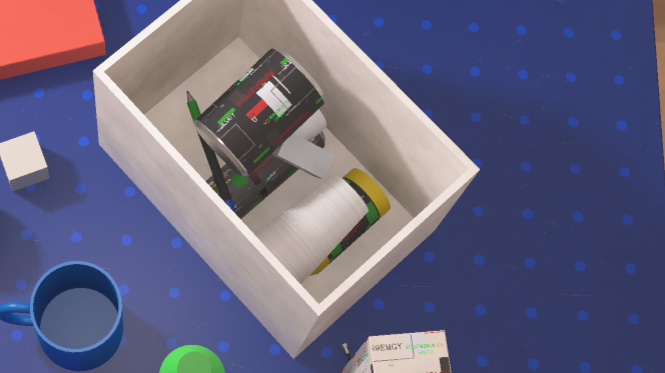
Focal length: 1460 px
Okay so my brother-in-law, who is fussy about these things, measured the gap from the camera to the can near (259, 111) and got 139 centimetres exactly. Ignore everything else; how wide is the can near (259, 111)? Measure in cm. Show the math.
Distance from the camera ≈ 139.0 cm (your figure)
Edges: (234, 83), (286, 138)
Span in pixels = √((286 − 234)² + (138 − 83)²) = 76 px
Real span = distance from the camera × span in pixels / focal length = 139.0 × 76 / 1460 = 7.2 cm
